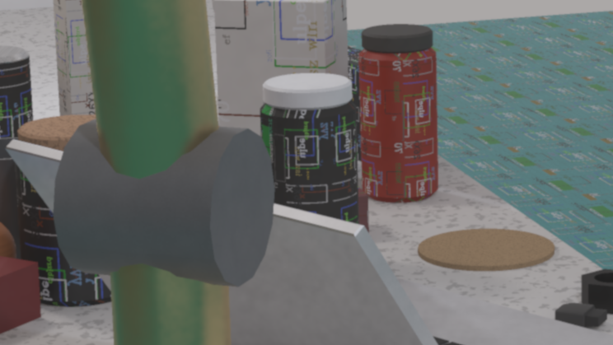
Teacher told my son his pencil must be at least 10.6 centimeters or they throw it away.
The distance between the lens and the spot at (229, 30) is 179.2 centimeters.
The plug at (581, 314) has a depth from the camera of 142.1 centimeters.
